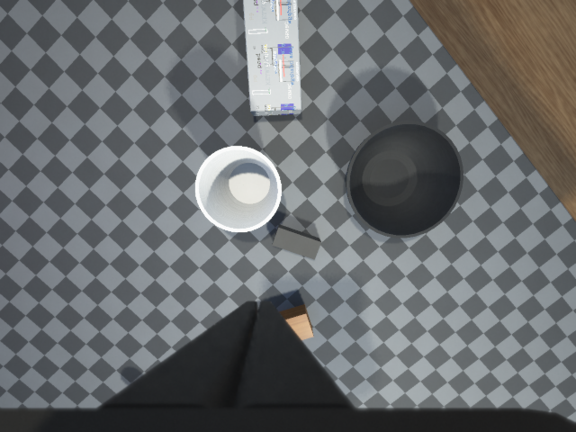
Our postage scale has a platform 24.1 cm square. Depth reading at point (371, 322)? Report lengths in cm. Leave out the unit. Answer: 37
